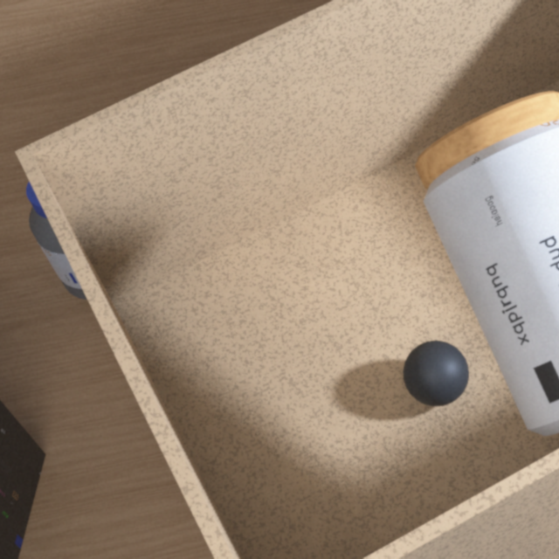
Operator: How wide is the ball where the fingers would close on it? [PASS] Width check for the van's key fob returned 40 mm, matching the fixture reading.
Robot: 39 mm
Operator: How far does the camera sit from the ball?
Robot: 673 mm
